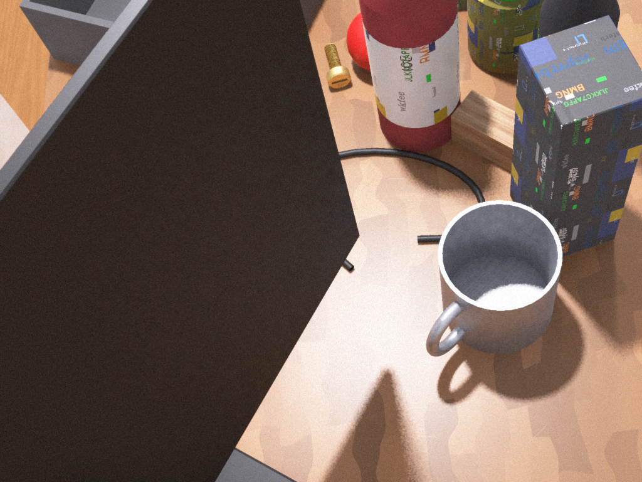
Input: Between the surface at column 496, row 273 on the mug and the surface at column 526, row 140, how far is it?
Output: Roughly 0.133 meters.
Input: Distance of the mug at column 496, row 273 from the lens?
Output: Roughly 0.764 meters.
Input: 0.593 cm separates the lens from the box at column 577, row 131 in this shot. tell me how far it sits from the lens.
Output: I think there's been a mix-up: it looks like 0.593 meters, not 0.593 cm.
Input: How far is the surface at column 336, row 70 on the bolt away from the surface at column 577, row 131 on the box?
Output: Roughly 0.321 meters.
